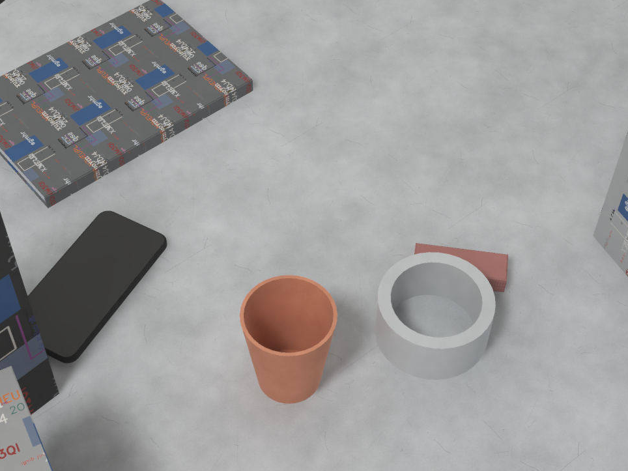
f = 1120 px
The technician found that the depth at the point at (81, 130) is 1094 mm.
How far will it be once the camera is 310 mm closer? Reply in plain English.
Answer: It works out to 784 mm.
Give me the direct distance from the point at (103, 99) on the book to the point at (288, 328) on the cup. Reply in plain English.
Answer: Straight line: 341 mm.
